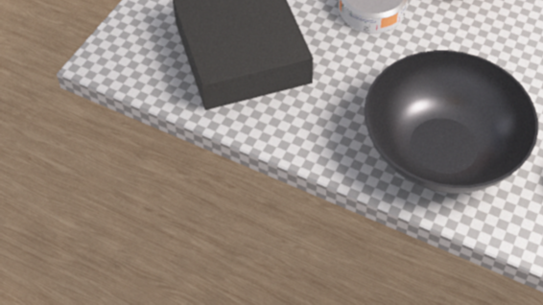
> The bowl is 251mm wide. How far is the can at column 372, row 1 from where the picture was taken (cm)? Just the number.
150.3
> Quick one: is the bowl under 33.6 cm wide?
yep
